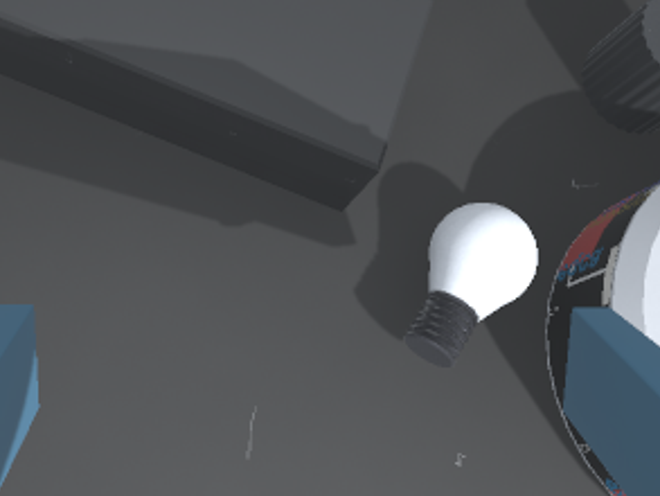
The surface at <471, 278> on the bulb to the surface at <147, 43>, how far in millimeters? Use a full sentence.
Between the surface at <471, 278> on the bulb and the surface at <147, 43>, the distance is 83 mm.
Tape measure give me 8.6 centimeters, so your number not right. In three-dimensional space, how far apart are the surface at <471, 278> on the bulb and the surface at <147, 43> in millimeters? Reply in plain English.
Straight-line distance, the surface at <471, 278> on the bulb to the surface at <147, 43>: 86 mm.
